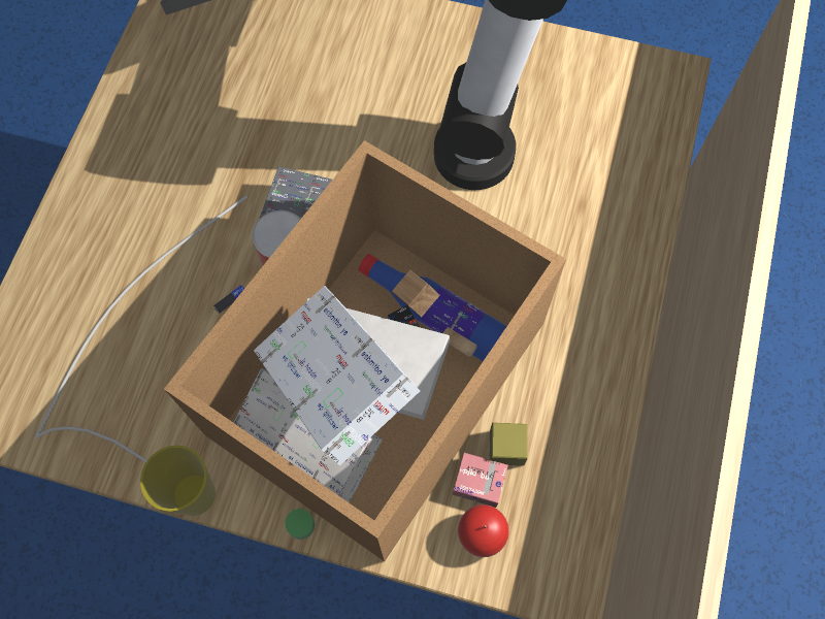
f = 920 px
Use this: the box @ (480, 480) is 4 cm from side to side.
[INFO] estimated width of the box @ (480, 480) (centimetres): 4
